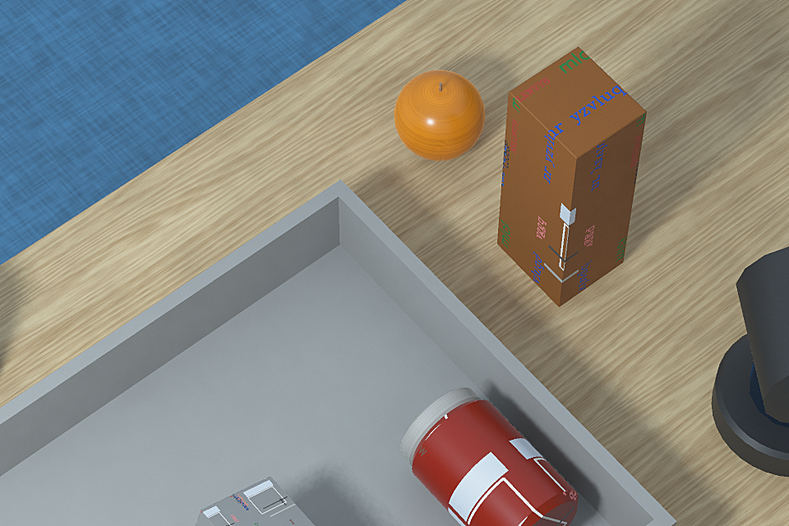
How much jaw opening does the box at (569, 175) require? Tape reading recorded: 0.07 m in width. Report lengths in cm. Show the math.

Physical span ≈ 7.0 cm (from the question)
There's nothing to calculate: the width is 7.0 cm.
